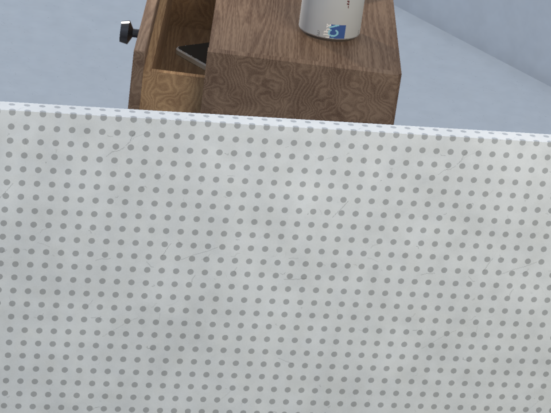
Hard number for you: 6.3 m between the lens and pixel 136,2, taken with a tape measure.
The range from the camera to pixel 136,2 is 6.3 m.
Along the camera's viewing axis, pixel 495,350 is 1.93 m out.
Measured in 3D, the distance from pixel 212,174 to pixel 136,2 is 4.55 m.
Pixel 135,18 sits 6.16 m from the camera.
